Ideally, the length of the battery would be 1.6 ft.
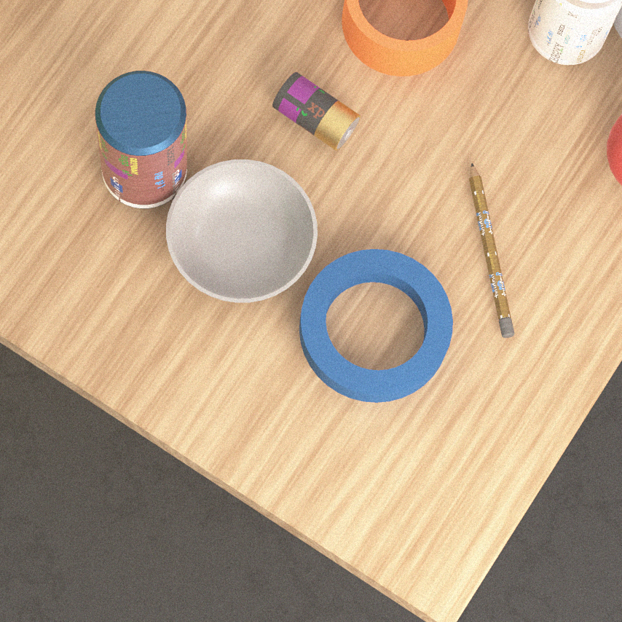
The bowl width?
In reality, the bowl is 0.4 ft wide.
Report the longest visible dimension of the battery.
The overall length of the battery works out to 0.2 ft.
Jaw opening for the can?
The span of the can from edge to edge is 0.2 ft.
